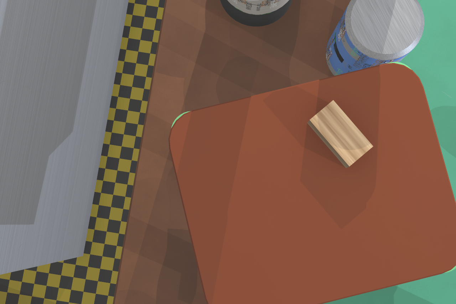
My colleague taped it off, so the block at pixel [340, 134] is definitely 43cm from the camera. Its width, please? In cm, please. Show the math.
Distance ~ 43.0 cm (given)
Edge pixels: (326, 145), (352, 123)
Span in the image = sqrt((352 - 326)**2 + (145 - 123)**2) = 34 px
Focal length ~ 690 px
Physical span = distance * span in the image / focal length = 43.0 * 34 / 690 = 2.1 cm
